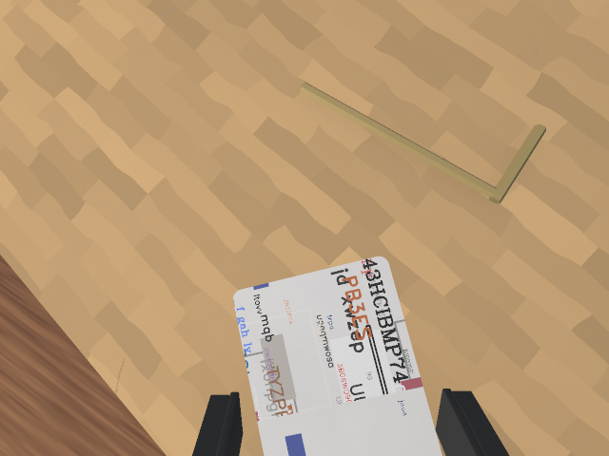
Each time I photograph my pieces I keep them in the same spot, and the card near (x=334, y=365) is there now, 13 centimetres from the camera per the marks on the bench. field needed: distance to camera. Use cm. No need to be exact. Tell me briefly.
13 centimetres, as you mentioned.
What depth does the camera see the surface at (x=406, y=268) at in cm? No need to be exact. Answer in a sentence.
The camera is 13 centimetres from the surface at (x=406, y=268).
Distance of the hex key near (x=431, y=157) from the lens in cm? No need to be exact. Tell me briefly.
13 centimetres from the camera.
